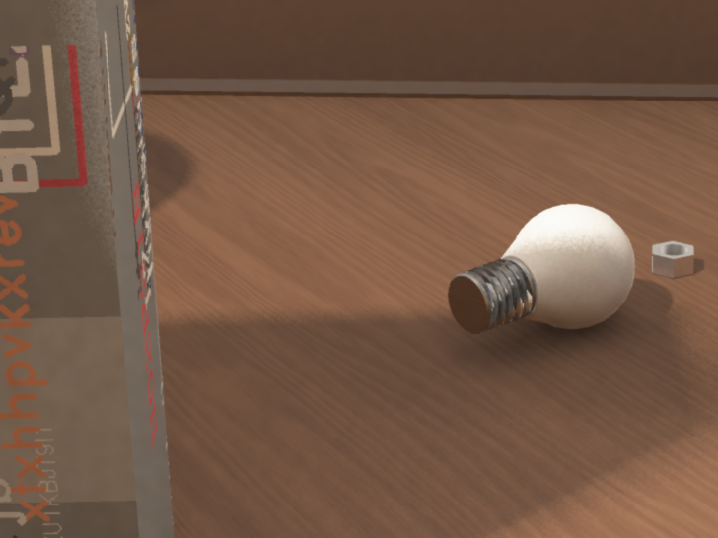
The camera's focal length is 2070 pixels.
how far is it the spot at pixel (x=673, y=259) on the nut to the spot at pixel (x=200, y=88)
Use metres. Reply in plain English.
I get 0.193 m.
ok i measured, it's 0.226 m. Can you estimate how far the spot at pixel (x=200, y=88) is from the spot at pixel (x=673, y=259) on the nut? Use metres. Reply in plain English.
It comes to 0.226 m.
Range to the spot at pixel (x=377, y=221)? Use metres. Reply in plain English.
The camera is 0.617 m from the spot at pixel (x=377, y=221).
